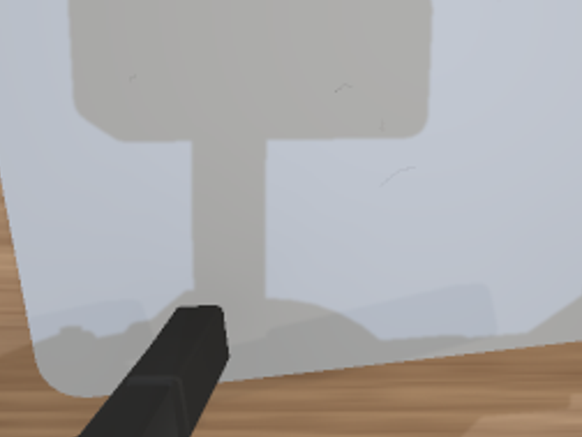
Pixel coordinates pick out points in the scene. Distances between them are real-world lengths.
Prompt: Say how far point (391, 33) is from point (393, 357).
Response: 75 millimetres

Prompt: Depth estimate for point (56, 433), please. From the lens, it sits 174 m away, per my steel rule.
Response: It looks closer to 174 millimetres, so I'd double-check that 174 m.

